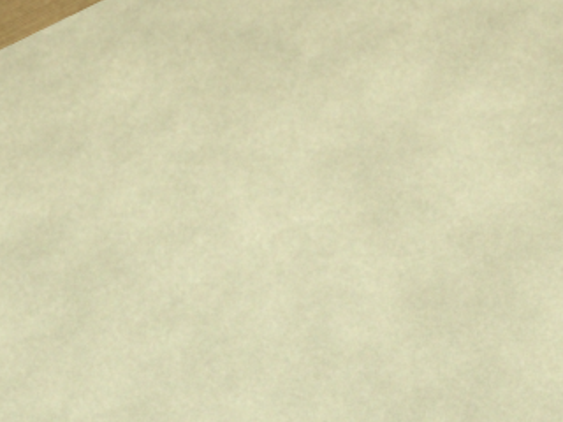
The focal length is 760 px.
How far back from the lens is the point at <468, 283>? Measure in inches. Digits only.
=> 11.1
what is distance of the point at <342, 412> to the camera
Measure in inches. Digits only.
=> 10.5
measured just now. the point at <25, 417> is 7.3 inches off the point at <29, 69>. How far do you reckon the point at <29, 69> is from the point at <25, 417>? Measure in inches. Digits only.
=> 7.3
